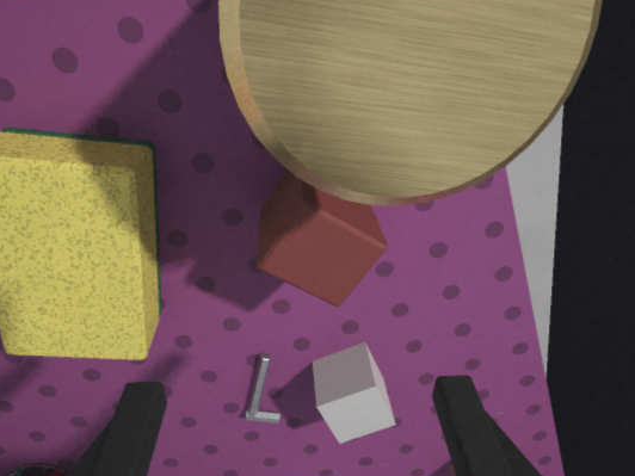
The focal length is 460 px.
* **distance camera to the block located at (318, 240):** 17.2 centimetres
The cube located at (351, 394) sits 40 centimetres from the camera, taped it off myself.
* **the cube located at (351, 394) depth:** 40 centimetres
